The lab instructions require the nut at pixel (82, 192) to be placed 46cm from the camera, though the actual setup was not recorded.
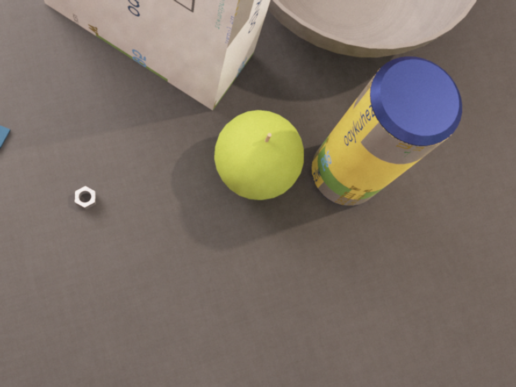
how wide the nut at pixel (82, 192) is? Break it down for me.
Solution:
Distance from the camera ≈ 40.3 cm
Edge pixels: (75, 198), (95, 198)
Size in pixels = 95 − 75 = 20 px
Focal length ≈ 590 px
Physical size = distance from the camera × size in pixels / focal length = 40.3 × 20 / 590 = 1.4 cm
